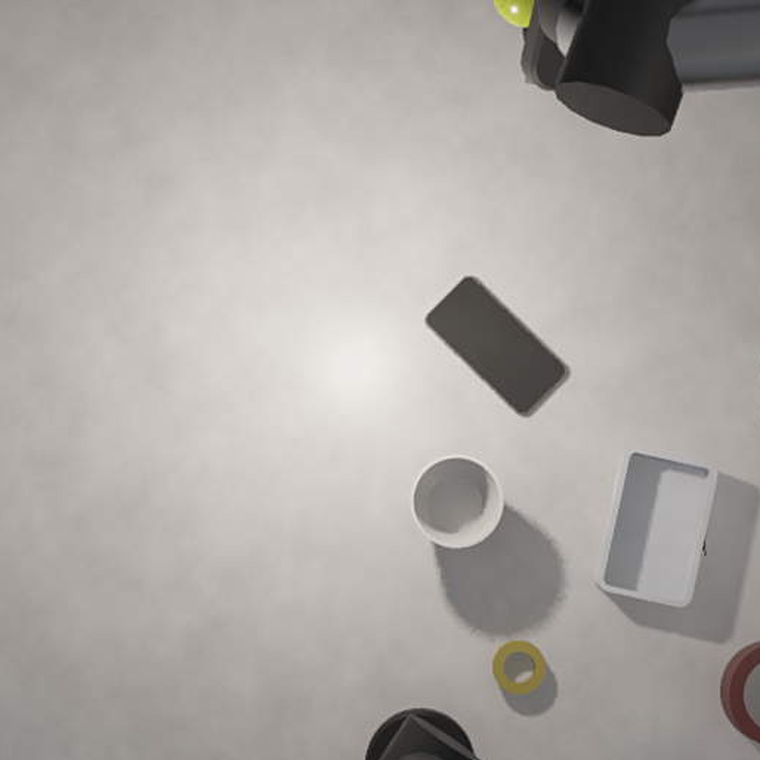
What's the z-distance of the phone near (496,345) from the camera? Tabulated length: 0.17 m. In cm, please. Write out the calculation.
Actual size = 17.0 cm (given)
Endpoints: (444, 295), (546, 394)
Size in the image = √((546 - 444)² + (394 - 295)²) = 142 px
Focal length ≈ 1560 px
Depth = focal length · actual size / size in the image = 1560 · 17.0 / 142 = 186.8 cm
